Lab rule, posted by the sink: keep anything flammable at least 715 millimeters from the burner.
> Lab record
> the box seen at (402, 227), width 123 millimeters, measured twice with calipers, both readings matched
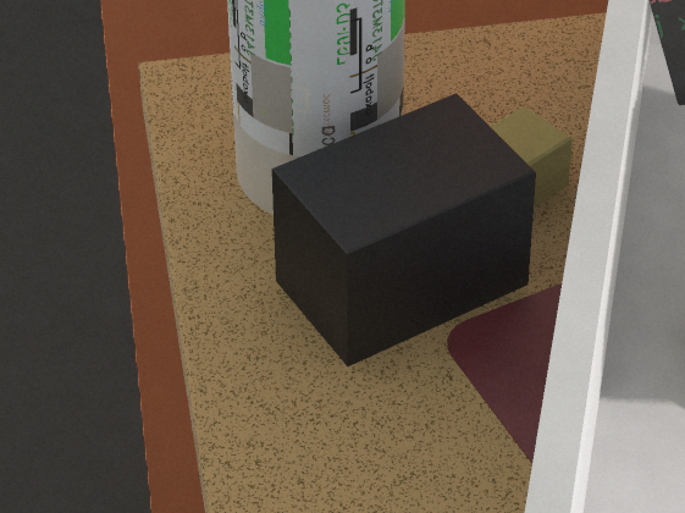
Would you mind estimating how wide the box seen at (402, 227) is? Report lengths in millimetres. 123 millimeters
